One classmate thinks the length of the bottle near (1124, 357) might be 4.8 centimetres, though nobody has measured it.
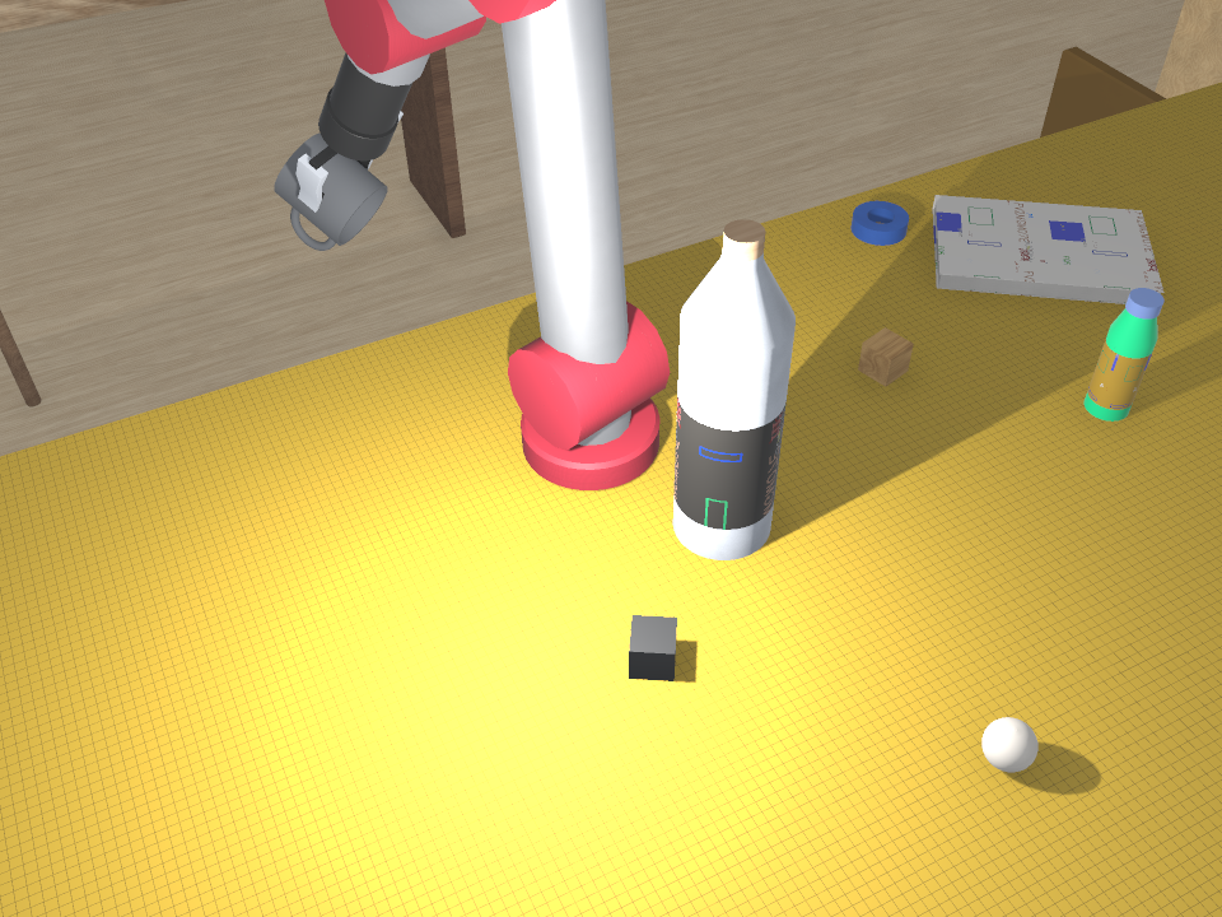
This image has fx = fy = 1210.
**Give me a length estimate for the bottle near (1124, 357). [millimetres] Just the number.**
136

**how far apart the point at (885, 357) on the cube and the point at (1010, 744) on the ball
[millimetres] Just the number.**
443

